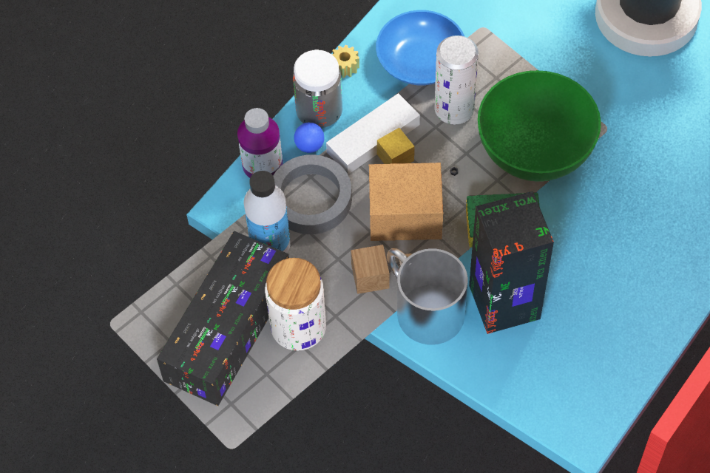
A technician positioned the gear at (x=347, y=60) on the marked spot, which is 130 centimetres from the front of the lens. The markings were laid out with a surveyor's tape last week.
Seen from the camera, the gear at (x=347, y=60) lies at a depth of 130 centimetres.
